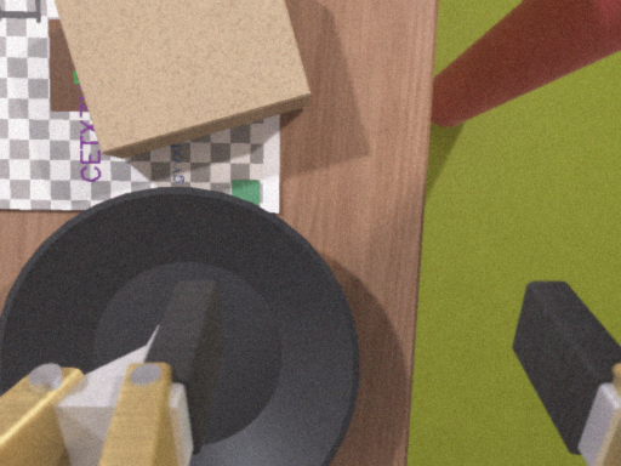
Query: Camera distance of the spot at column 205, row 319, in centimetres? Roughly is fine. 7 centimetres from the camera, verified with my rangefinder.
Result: 7 centimetres
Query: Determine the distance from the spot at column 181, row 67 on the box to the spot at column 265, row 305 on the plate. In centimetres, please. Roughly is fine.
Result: 8 centimetres
